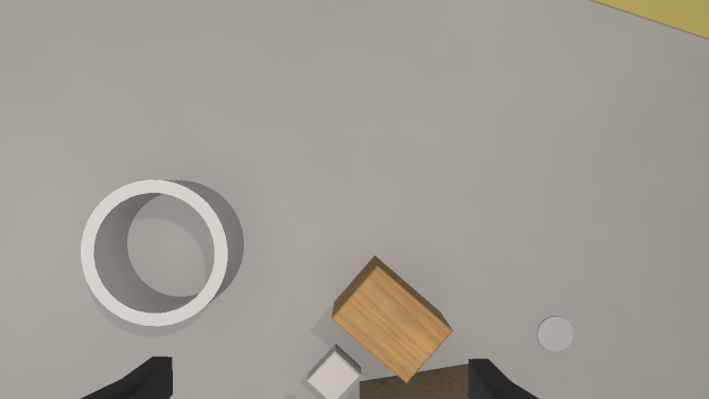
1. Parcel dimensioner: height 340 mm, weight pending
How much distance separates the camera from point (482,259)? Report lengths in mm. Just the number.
373
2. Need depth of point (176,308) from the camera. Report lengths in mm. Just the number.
329
